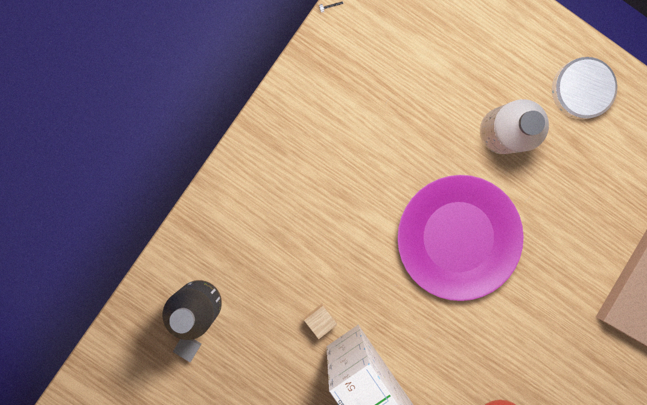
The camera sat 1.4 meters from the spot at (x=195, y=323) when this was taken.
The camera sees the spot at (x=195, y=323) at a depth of 1.4 meters.
